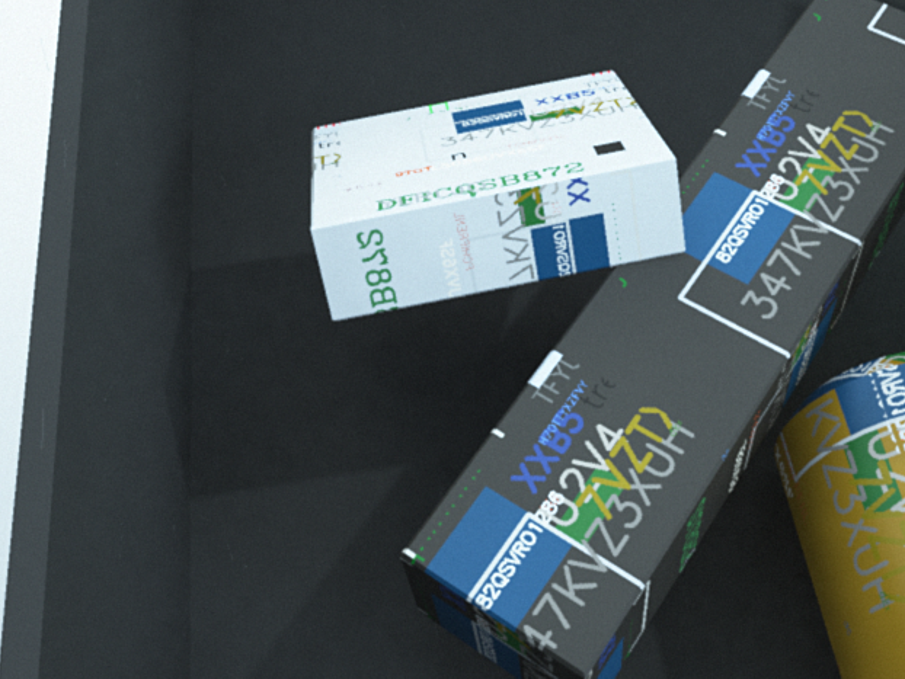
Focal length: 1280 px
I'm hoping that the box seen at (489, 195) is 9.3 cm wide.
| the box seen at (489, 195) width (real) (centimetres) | 8.4 |
